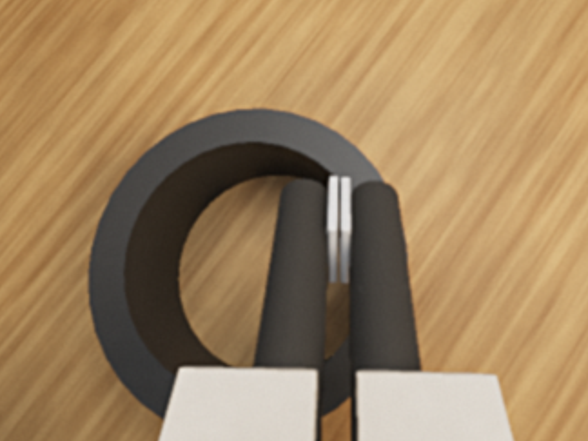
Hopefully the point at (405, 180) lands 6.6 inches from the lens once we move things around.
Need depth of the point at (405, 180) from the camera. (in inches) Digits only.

8.4

